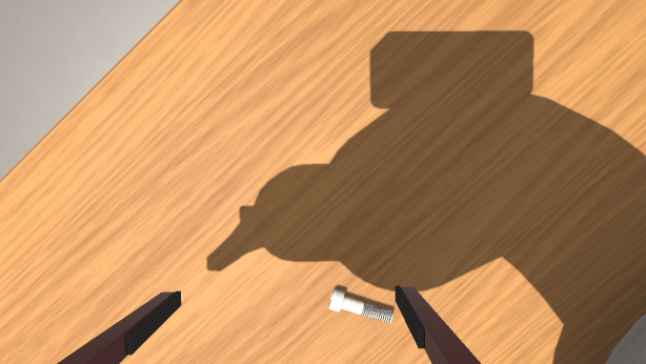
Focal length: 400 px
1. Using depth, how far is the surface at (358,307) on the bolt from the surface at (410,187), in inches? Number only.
2.3
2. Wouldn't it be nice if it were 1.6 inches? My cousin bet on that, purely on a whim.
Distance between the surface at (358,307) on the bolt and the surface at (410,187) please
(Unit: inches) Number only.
2.3
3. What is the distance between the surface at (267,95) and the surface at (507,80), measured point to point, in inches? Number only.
4.1
